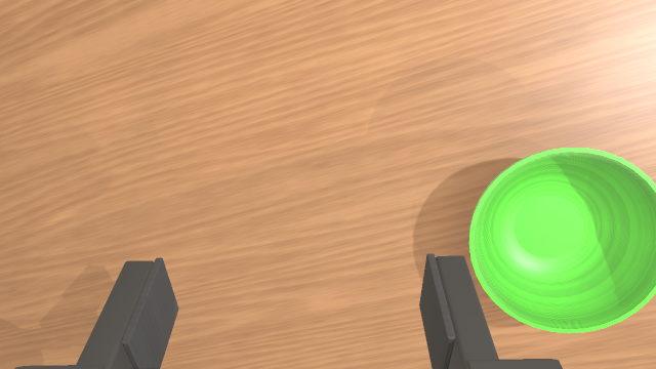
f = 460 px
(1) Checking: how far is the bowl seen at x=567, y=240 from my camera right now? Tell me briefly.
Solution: 36.6cm from the camera.
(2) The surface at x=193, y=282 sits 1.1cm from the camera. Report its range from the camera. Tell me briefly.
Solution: That 1.1cm doesn't fit this picture. I'd estimate 43.6cm.
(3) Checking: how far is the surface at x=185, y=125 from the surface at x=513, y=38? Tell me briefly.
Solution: They're about 28.3cm apart.
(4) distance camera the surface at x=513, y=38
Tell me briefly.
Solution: Approximately 35.7cm.
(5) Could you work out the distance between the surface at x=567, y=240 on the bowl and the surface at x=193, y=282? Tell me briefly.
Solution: 32.6cm
